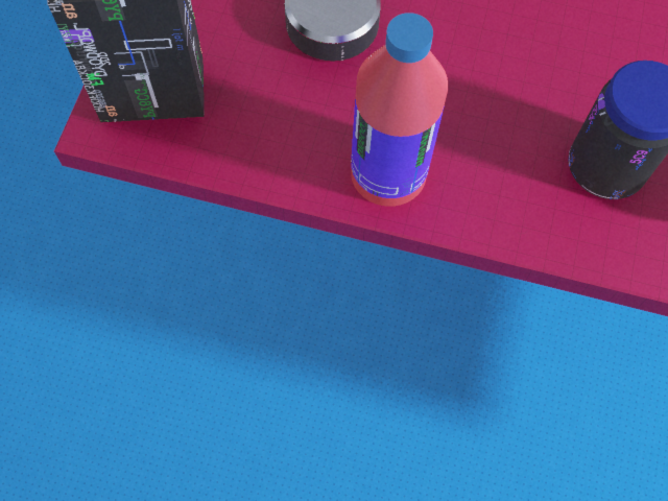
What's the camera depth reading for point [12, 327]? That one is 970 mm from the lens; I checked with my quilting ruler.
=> 970 mm
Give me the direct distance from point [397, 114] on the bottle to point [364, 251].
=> 591 mm
